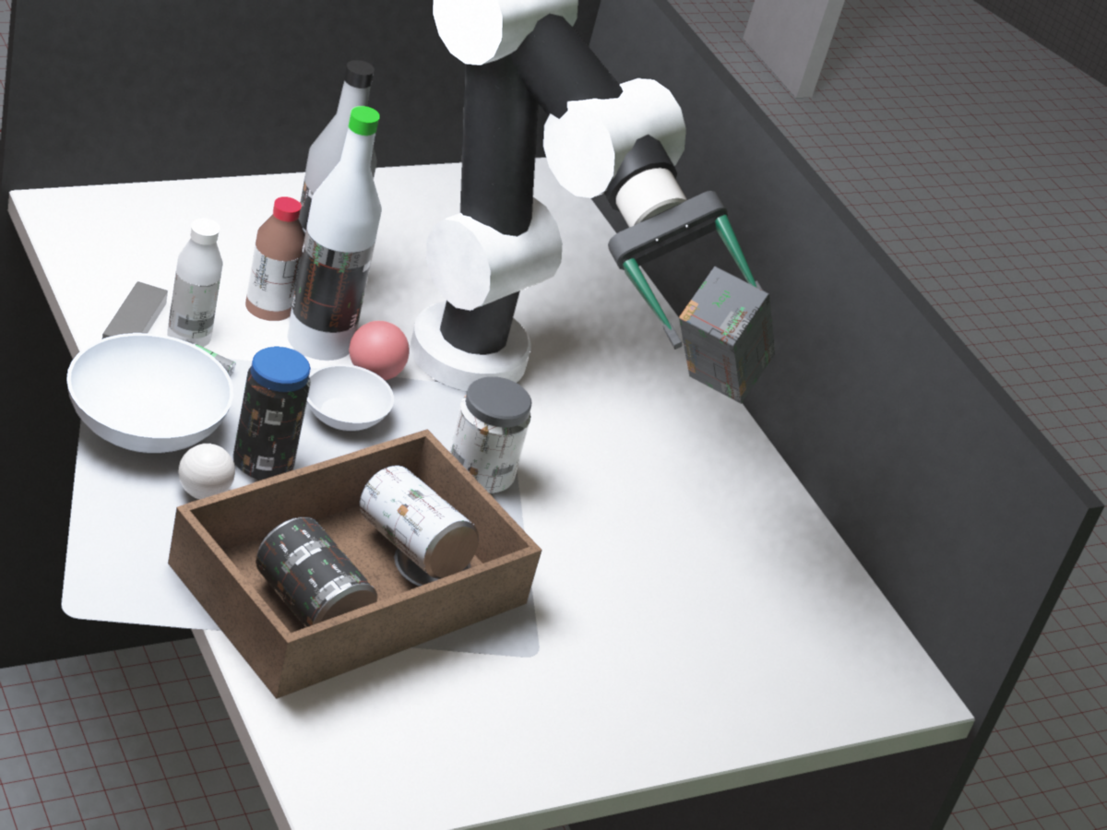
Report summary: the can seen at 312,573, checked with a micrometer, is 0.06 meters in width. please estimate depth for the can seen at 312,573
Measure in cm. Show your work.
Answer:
True size: about 6.0 cm (as stated)
Edges: (283, 600), (341, 551)
Size in the image = sqrt((341 - 283)^2 + (600 - 551)^2) = 76 px
Focal length: about 2220 px
Depth = focal length * true size / size in the image = 2220 * 6.0 / 76 = 175.3 cm
